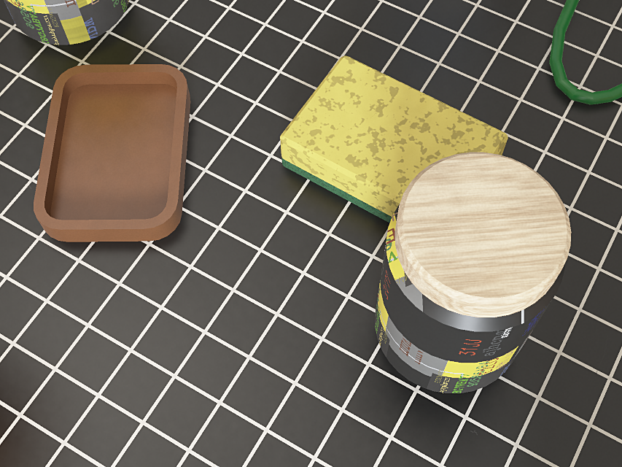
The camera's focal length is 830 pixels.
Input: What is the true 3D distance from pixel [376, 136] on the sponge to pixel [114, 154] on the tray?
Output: 13.5 centimetres
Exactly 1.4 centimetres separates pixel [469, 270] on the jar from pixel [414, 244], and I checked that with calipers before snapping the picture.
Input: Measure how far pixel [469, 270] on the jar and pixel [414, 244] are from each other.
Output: 1.4 centimetres
